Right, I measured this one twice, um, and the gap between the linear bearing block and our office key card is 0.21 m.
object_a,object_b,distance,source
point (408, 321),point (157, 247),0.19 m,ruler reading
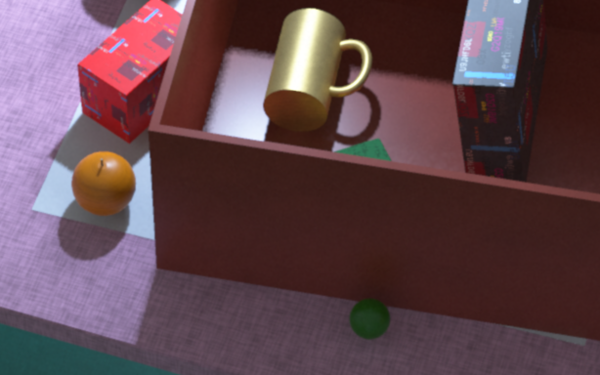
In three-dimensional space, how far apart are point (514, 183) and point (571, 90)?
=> 0.28 m
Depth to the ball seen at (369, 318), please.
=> 1.6 m
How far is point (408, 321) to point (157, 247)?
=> 0.19 m
